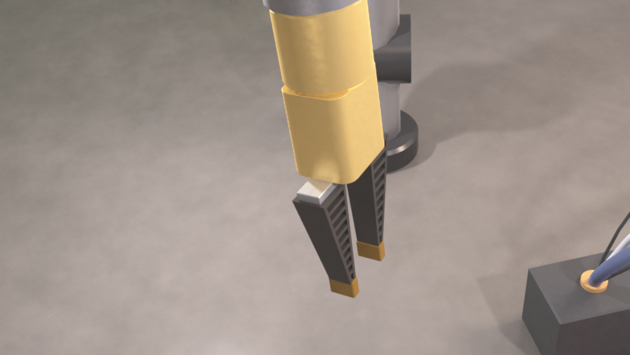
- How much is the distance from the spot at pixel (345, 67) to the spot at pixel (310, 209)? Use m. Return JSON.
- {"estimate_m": 0.094}
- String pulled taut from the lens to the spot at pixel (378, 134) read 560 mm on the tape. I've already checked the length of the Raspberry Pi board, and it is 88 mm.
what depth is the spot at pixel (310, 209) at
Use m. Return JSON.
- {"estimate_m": 0.544}
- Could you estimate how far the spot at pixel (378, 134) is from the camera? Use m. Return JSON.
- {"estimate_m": 0.56}
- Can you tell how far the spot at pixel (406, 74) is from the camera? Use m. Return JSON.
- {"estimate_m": 1}
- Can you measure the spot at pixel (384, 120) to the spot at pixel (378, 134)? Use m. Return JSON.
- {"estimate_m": 0.507}
